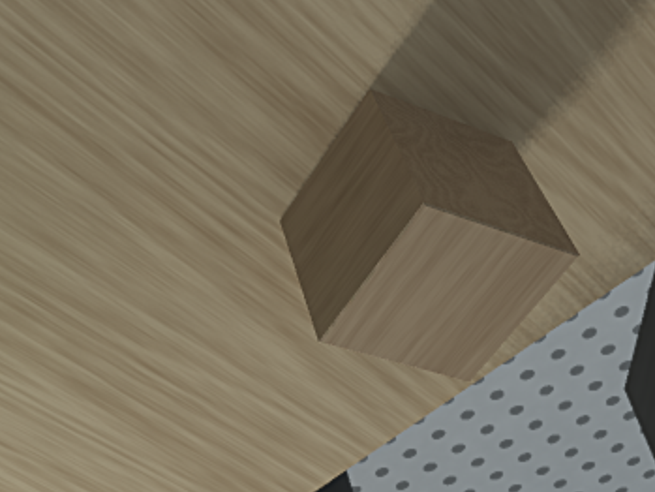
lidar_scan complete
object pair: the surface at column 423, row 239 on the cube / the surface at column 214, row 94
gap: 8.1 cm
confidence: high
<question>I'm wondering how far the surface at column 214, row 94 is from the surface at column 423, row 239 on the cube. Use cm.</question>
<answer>It comes to 8.1 cm.</answer>
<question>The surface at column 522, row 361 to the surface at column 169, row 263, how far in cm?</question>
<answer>Straight line: 190 cm.</answer>
